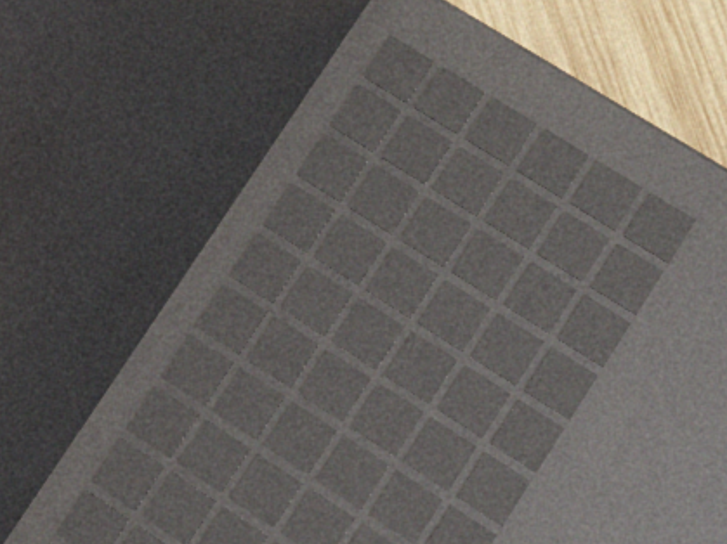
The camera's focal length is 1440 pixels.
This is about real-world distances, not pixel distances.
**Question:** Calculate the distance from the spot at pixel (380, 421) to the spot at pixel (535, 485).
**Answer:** 50 mm

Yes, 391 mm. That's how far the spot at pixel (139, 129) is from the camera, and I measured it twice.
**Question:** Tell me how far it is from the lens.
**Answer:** 391 mm

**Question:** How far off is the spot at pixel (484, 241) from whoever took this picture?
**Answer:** 444 mm

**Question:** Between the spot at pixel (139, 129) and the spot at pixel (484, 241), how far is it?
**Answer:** 116 mm

